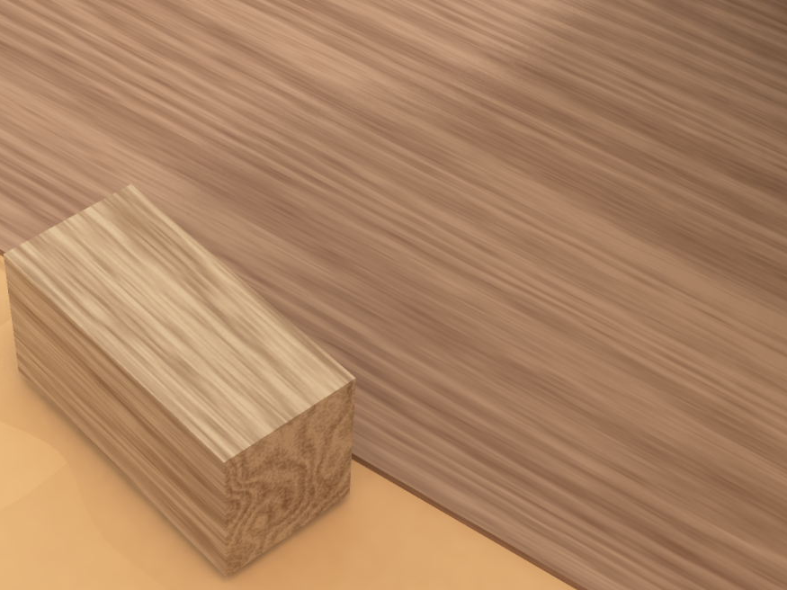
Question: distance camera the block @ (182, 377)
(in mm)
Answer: approx. 400 mm

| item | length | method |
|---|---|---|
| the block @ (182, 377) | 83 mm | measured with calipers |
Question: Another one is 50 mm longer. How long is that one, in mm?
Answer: 133 mm

